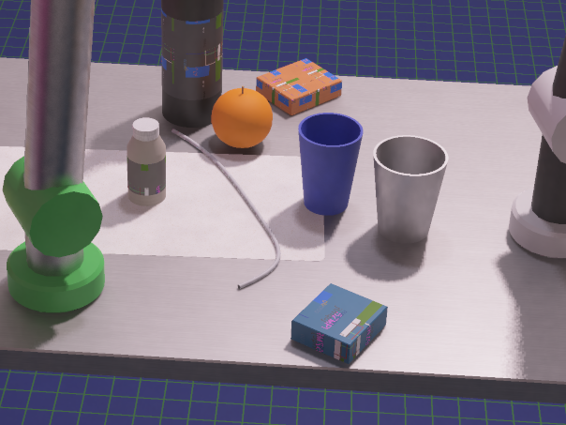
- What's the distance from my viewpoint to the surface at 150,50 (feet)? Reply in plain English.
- The camera is separated from the surface at 150,50 by 12.6 feet.
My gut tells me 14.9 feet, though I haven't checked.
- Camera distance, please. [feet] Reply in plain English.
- The depth of the surface at 150,50 is 12.6 feet.
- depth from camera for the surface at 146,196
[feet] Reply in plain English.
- The range from the camera to the surface at 146,196 is 6 feet.
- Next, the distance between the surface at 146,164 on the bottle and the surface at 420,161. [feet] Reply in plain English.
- The segment joining the surface at 146,164 on the bottle and the surface at 420,161 has a length of 1 foot.
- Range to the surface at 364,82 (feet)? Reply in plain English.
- The surface at 364,82 has a depth from the camera of 6.8 feet.
